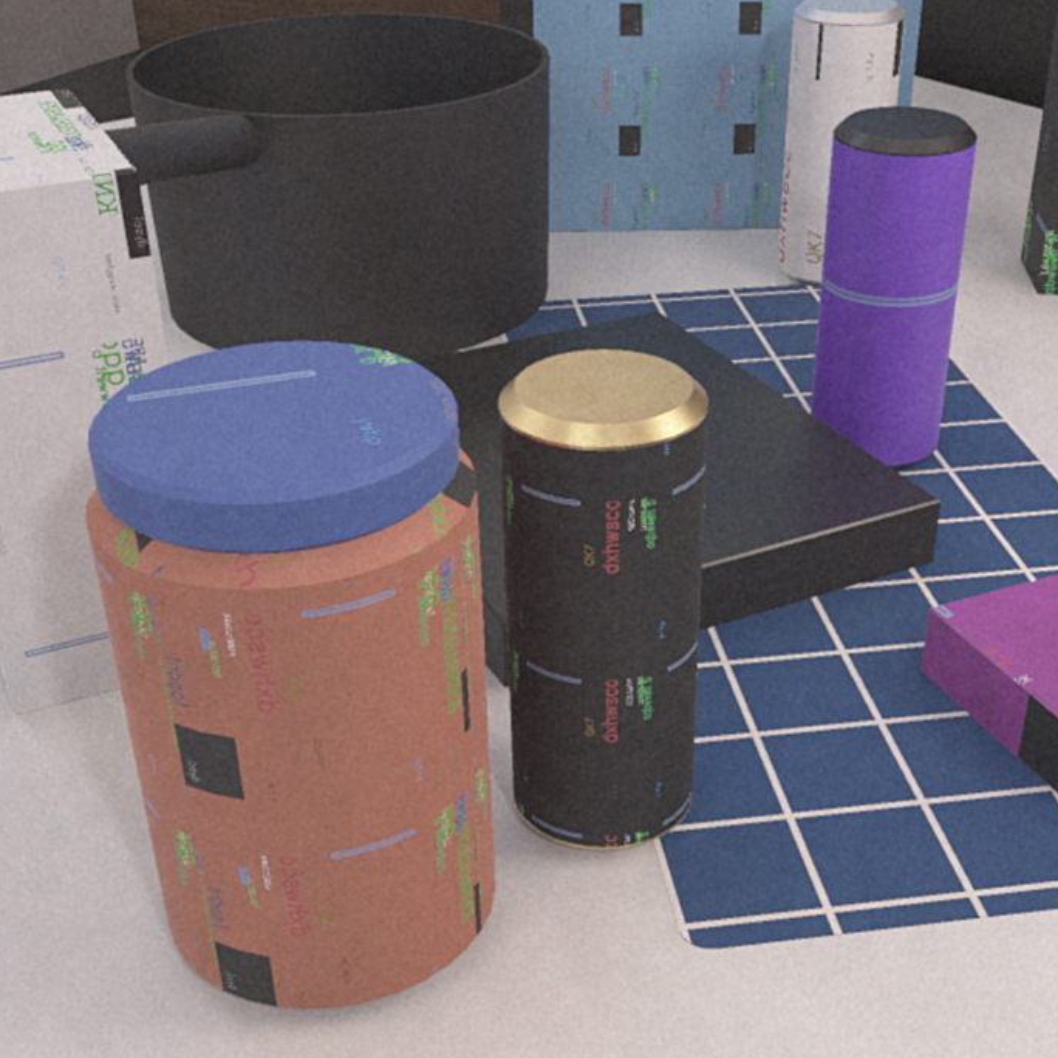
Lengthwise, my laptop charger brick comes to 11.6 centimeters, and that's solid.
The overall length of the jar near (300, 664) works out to 16.4 centimeters.
